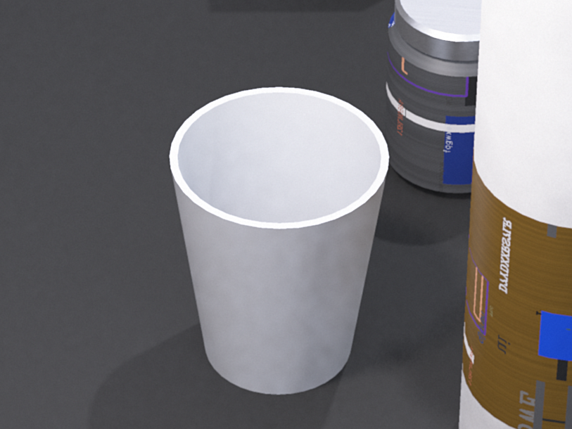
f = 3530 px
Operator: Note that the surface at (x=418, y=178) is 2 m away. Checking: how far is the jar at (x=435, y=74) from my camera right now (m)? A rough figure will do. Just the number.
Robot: 1.9
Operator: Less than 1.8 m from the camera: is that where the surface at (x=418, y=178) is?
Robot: nope
